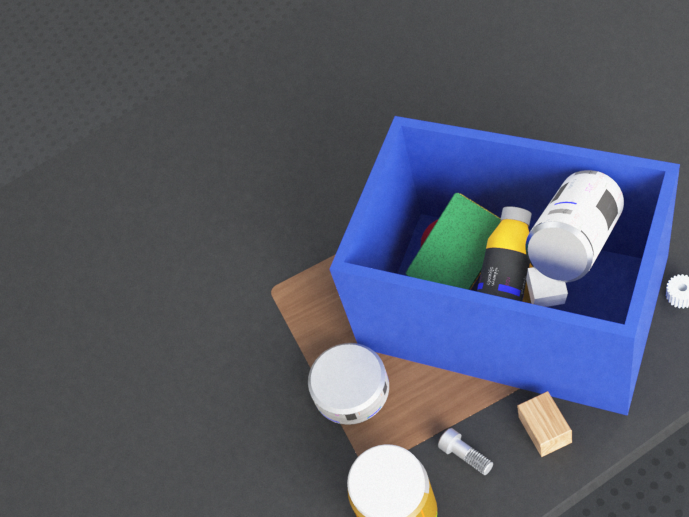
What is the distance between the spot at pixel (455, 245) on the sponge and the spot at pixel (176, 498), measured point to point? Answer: 15.9 inches
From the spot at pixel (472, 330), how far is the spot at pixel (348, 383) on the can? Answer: 6.2 inches
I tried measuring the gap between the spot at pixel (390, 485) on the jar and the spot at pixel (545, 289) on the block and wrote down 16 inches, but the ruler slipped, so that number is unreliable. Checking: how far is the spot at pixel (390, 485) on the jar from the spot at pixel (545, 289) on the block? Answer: 9.6 inches
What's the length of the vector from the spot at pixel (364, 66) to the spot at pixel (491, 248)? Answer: 17.3 inches
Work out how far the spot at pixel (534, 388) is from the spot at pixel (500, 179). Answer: 9 inches
